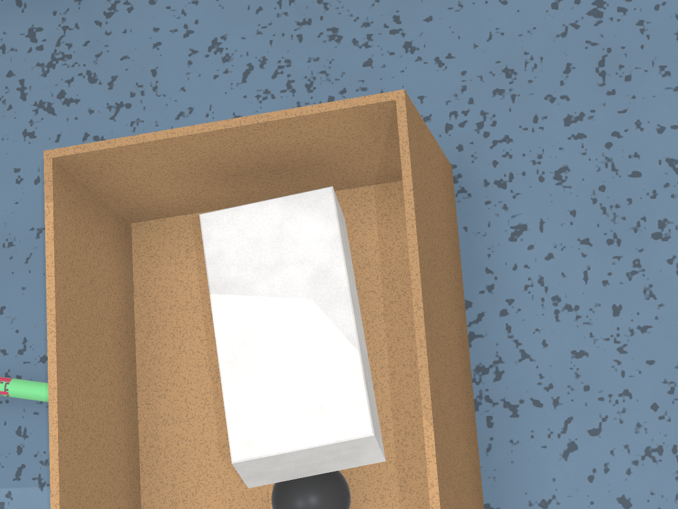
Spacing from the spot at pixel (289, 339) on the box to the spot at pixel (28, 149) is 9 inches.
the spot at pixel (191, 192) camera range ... 37 inches
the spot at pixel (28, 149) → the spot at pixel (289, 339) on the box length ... 9 inches
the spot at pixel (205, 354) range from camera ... 37 inches
